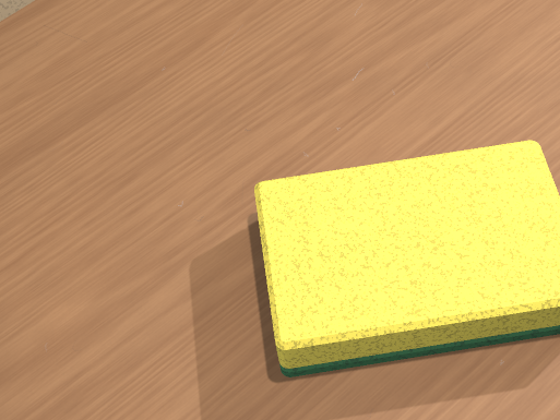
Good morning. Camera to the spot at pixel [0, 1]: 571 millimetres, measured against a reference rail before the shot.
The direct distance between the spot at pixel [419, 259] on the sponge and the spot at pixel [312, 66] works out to 165 millimetres.
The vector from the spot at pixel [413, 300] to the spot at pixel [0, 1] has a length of 331 millimetres.
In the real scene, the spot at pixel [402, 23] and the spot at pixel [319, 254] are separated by 192 millimetres, point to point.
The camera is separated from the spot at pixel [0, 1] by 571 millimetres.
